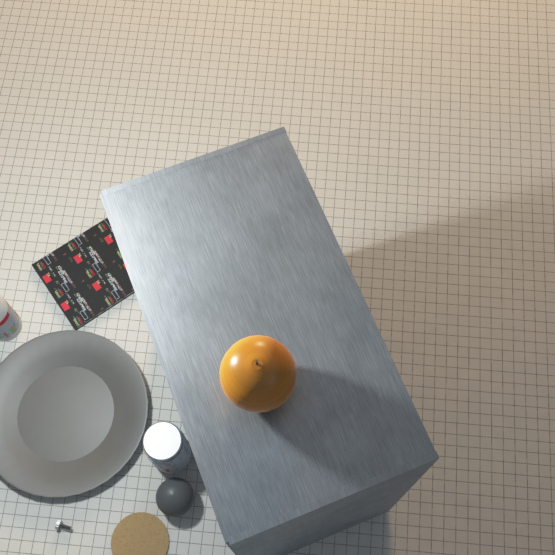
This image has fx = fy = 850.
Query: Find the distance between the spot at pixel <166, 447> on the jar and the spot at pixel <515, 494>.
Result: It comes to 0.53 m.
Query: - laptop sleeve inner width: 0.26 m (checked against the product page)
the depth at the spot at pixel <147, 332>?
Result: That's 1.38 m.
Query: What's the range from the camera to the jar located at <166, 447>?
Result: Maybe 1.2 m.
